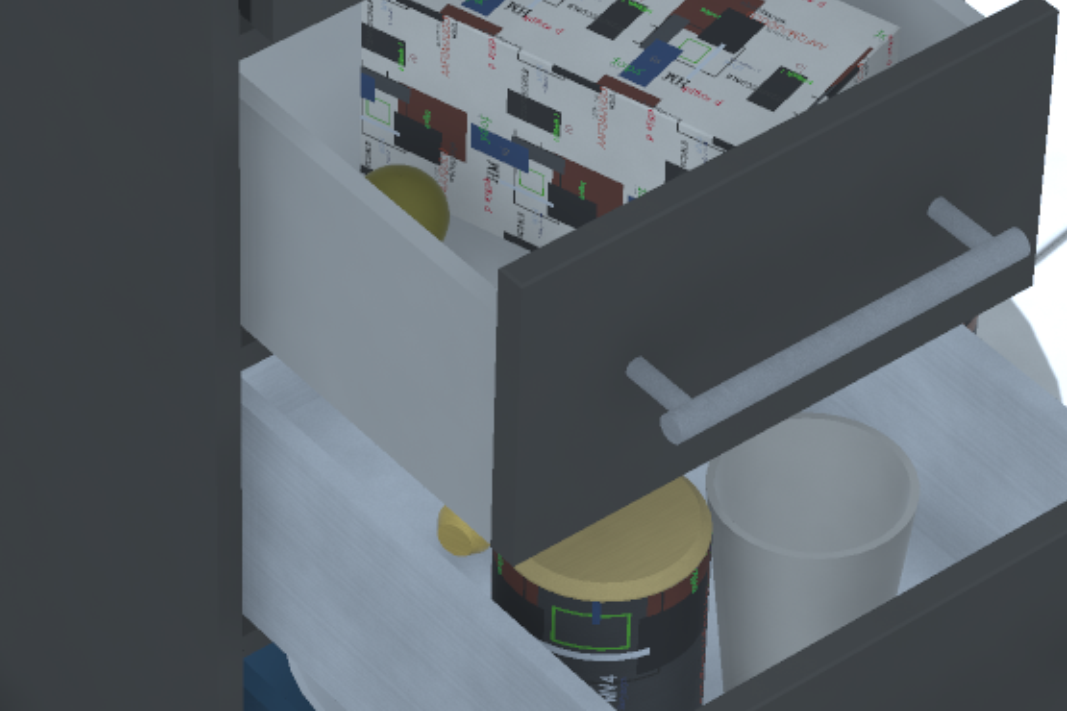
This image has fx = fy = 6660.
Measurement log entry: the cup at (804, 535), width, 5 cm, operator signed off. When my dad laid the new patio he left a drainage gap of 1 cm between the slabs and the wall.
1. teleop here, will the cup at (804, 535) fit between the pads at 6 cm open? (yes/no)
yes
